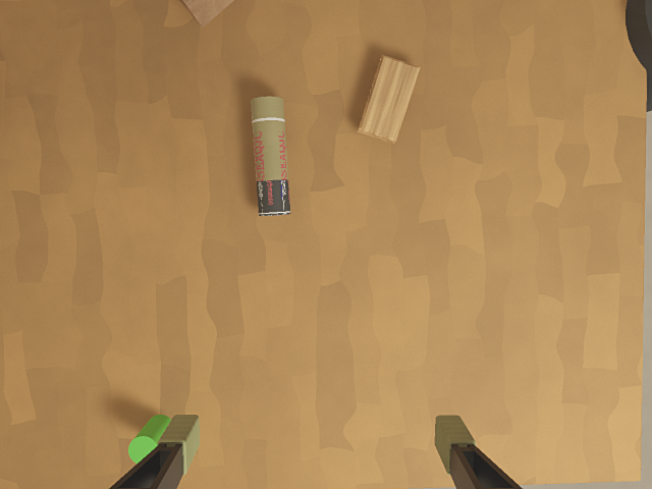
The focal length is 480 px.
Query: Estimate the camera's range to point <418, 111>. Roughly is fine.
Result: approximately 28 cm
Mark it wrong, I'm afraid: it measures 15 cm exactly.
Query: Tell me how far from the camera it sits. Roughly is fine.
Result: 15 cm
